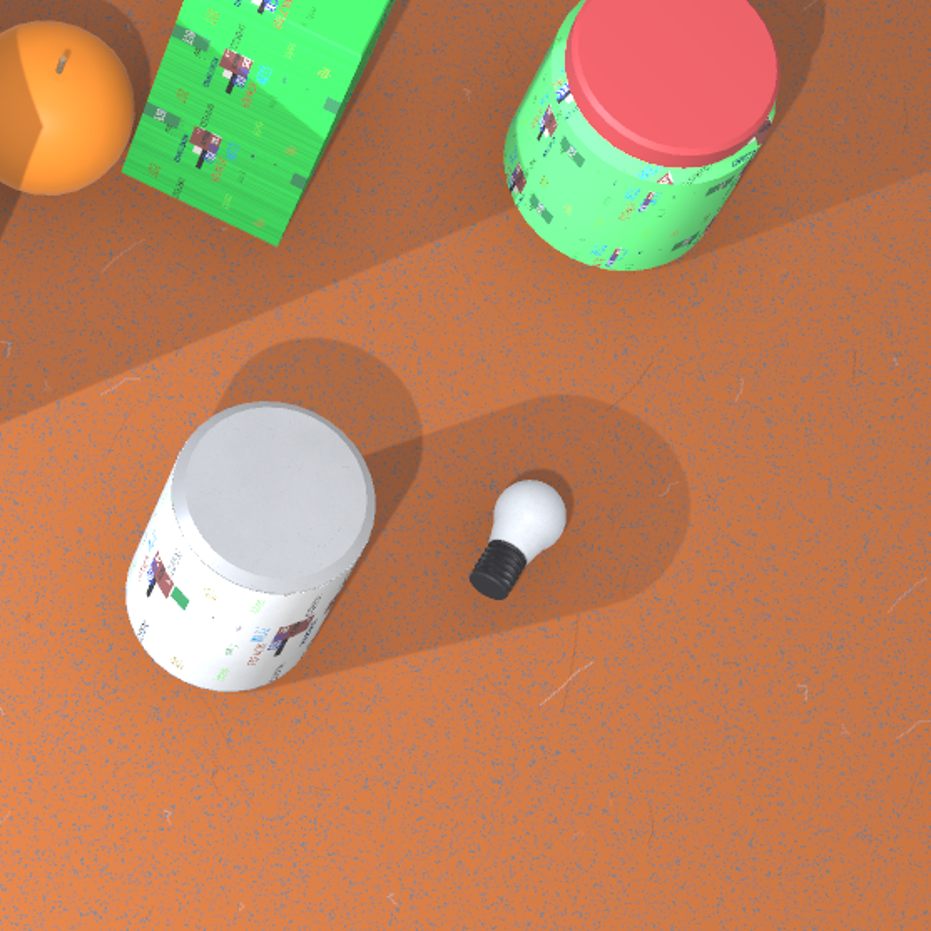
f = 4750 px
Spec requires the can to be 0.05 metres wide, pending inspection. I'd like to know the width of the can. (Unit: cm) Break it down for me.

Distance from the camera ≈ 169.2 cm
Edge pixels: (160, 498), (337, 596)
Size in pixels = √((337 - 160)² + (596 - 498)²) = 202 px
True size = distance from the camera · size in pixels / focal length = 169.2 · 202 / 4750 = 7.2 cm
